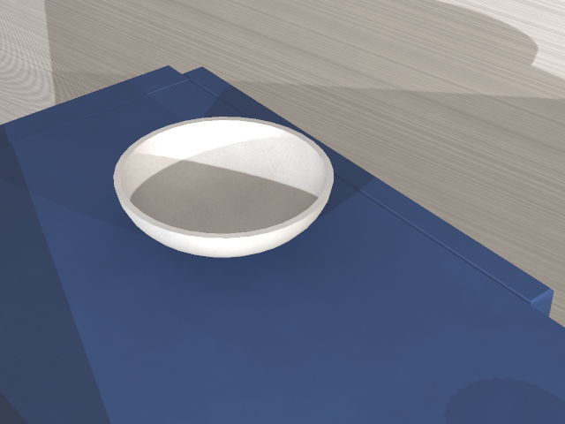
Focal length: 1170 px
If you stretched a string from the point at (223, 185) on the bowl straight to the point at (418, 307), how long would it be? 0.109m
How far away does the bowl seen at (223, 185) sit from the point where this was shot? 0.508m
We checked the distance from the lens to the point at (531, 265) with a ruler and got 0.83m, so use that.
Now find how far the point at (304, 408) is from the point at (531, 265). 0.46m
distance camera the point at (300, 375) 0.416m
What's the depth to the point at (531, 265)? 0.83m
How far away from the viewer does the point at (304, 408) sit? 0.403m
